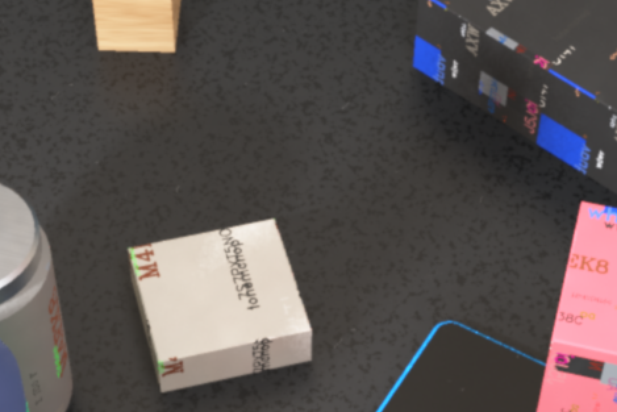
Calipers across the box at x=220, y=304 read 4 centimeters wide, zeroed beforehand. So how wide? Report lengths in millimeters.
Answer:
40 millimeters.
